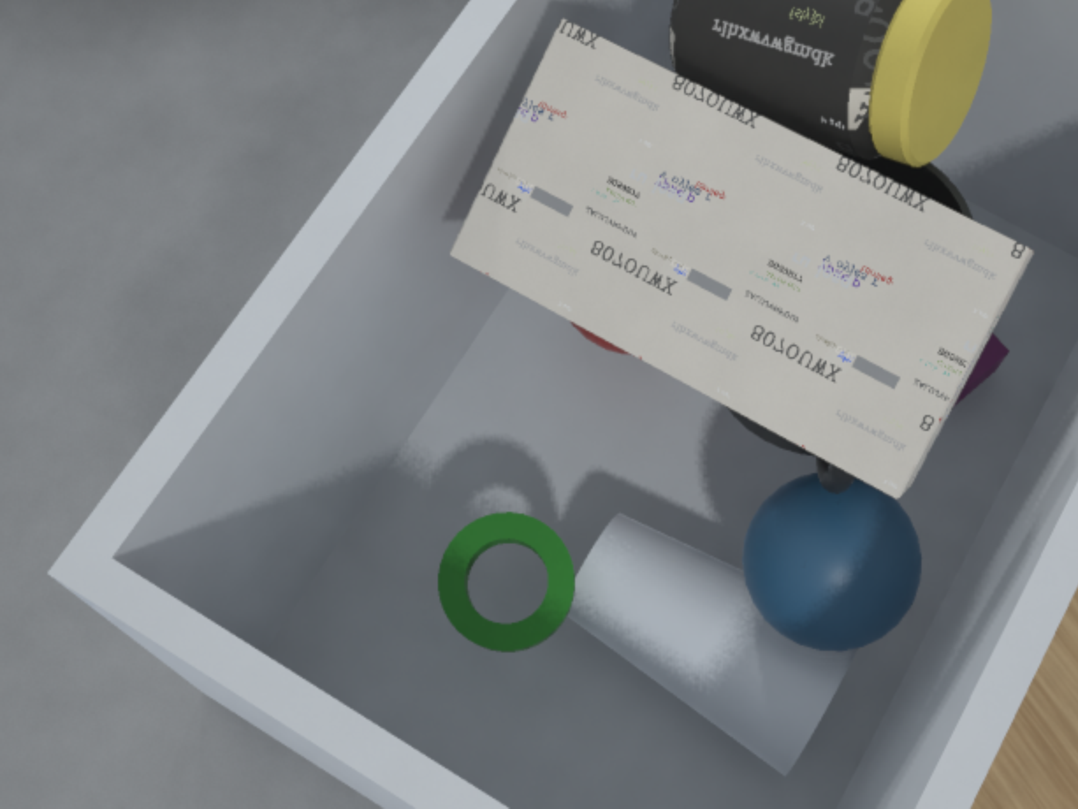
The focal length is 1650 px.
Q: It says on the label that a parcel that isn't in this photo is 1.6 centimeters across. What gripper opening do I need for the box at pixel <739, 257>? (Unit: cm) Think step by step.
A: Distance ≈ 53.6 cm
Opposite edges: (677, 376), (797, 135)
Size in pixels = √((797 - 677)² + (376 - 135)²) = 269 px
Real size = distance · size in pixels / focal length = 53.6 · 269 / 1650 = 8.7 cm
